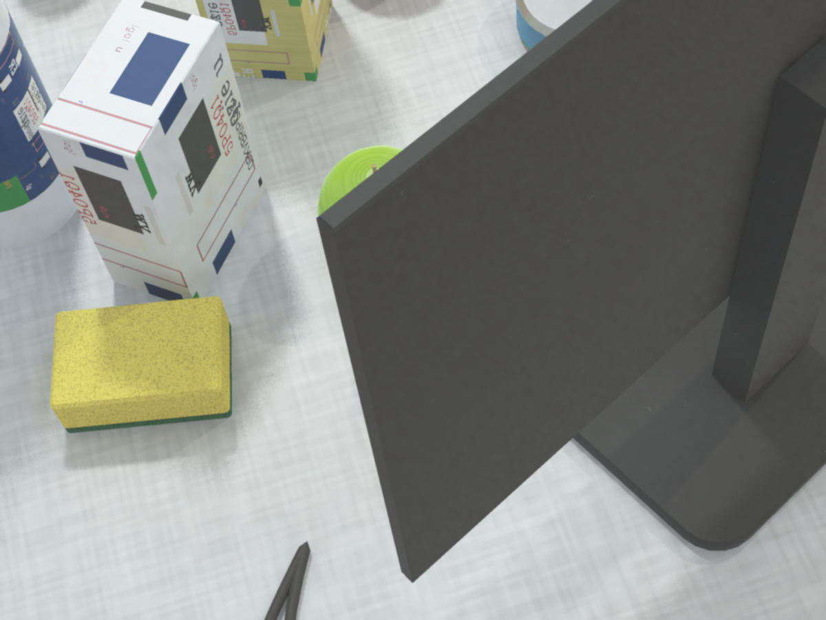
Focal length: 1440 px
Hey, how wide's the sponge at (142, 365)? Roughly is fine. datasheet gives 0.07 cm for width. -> It looks closer to 0.07 m, so I'd double-check that 0.07 cm.
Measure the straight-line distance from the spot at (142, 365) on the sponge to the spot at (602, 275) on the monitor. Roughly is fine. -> around 0.33 m
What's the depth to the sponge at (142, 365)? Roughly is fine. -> around 0.83 m
